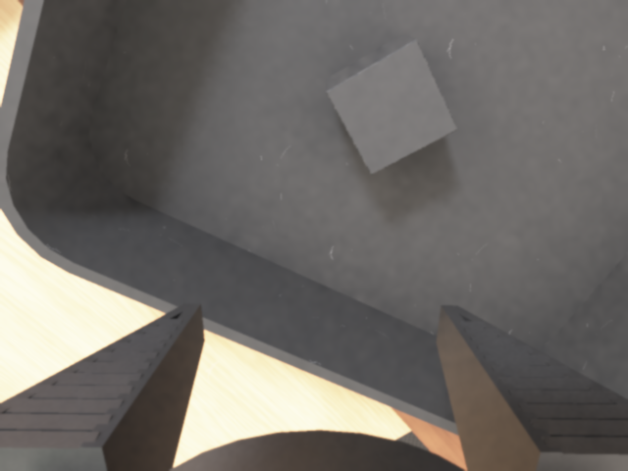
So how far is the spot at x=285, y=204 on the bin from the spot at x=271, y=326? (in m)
0.067 m.
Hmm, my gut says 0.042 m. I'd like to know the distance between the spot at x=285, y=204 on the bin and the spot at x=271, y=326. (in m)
0.067 m.
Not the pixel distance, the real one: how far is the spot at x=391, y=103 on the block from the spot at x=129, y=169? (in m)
0.137 m.
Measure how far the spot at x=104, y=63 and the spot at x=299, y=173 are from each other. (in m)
0.103 m.
